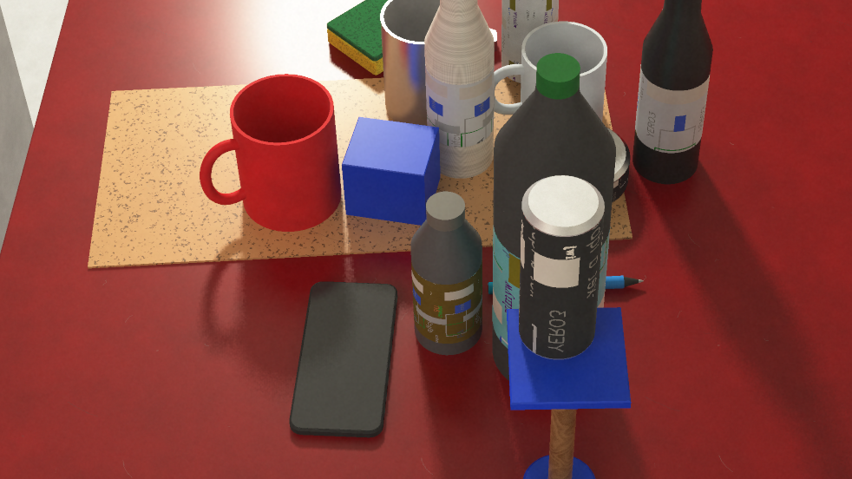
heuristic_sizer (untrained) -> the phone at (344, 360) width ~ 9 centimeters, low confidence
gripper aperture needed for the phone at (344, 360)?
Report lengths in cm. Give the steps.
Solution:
Depth ≈ 130.0 cm
Opposite edges: (300, 354), (389, 364)
Apparent span = √((389 - 300)² + (364 - 354)²) = 90 px
Focal length ≈ 1610 px
Physical span = depth × apparent span / focal length = 130.0 × 90 / 1610 = 7.3 cm
